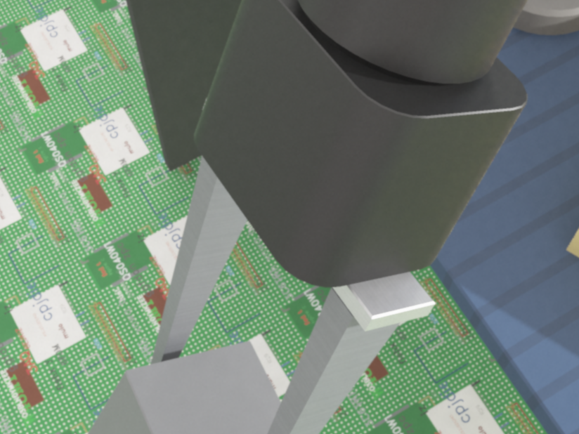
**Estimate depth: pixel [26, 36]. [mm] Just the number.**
1974

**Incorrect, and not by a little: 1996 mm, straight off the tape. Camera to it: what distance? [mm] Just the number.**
1996

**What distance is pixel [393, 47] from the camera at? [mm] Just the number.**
252

